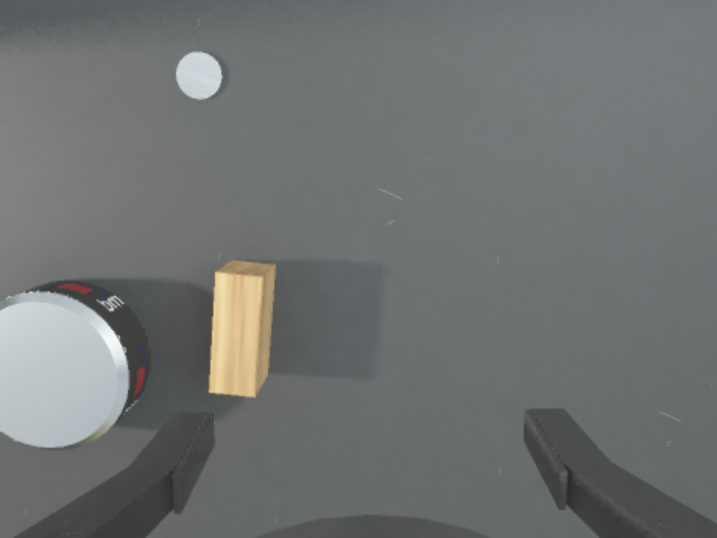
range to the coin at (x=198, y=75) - 11.4 inches
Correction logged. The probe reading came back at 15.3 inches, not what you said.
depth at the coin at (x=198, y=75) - 15.3 inches
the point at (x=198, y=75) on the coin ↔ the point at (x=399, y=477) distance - 13 inches
